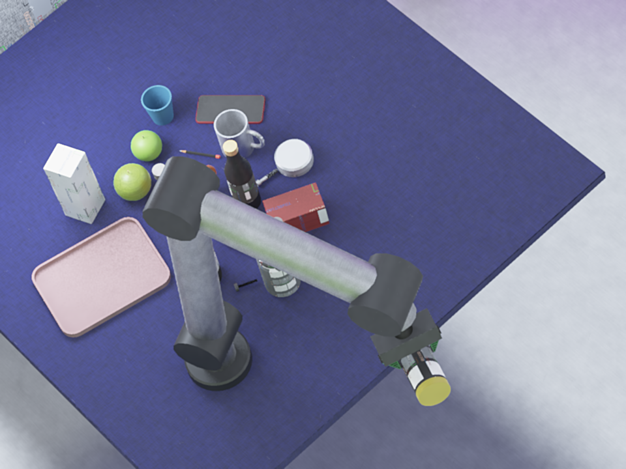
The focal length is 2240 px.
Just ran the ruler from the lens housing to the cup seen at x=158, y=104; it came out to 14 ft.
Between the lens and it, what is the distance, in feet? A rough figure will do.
14
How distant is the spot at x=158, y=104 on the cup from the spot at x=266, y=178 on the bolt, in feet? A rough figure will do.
1
